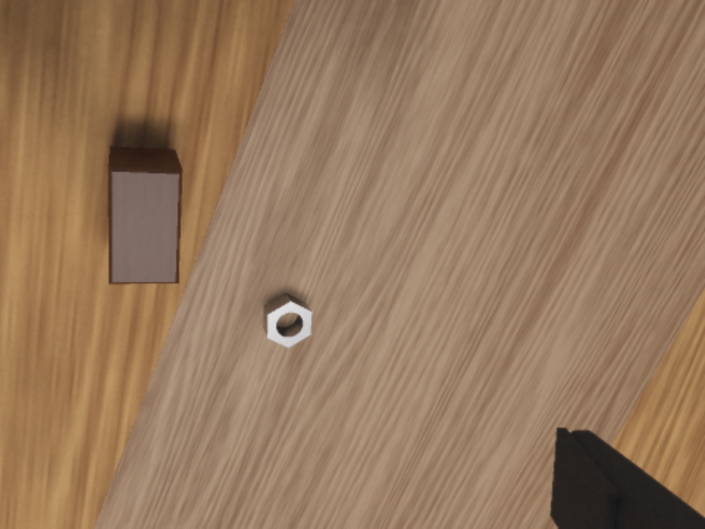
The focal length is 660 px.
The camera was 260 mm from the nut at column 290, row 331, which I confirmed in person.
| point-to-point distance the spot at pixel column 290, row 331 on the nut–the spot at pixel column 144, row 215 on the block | 83 mm. |
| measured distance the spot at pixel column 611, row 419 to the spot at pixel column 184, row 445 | 213 mm. |
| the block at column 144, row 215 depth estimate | 199 mm. |
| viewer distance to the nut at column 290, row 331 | 260 mm. |
